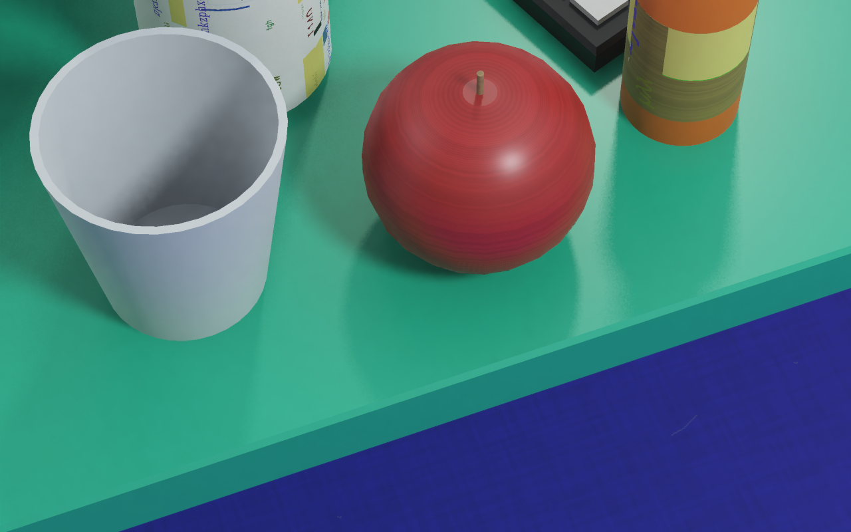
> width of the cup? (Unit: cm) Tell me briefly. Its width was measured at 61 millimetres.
From what you told me, 6.1 cm.
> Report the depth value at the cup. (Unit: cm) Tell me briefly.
The depth is 58.4 cm.
